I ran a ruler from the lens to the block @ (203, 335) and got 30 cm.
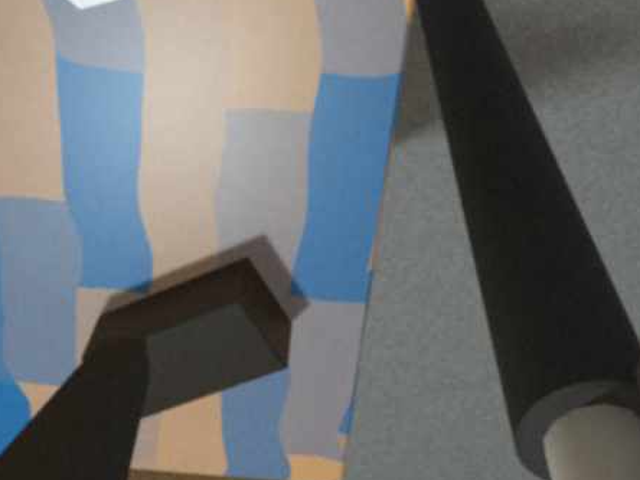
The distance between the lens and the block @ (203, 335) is 30 cm.
